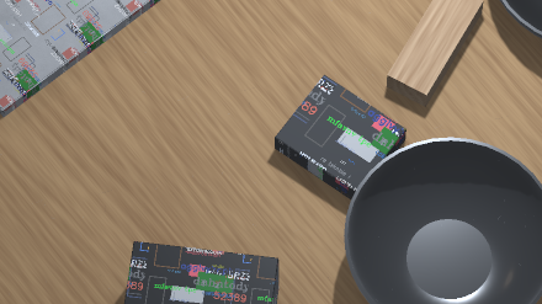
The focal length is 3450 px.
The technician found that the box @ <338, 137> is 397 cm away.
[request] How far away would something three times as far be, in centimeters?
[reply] 1191
